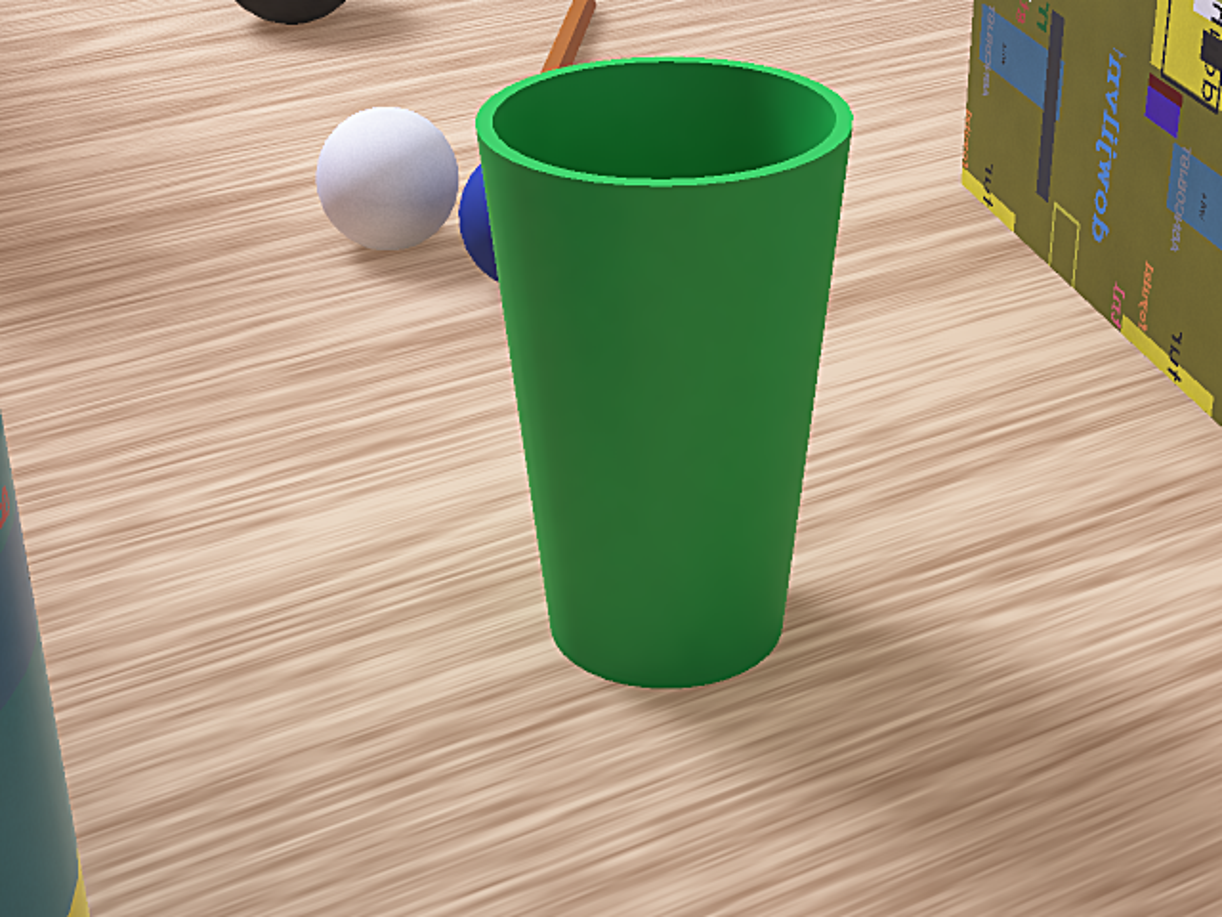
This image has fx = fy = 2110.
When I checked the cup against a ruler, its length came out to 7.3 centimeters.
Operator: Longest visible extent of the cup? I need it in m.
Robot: 0.073 m.
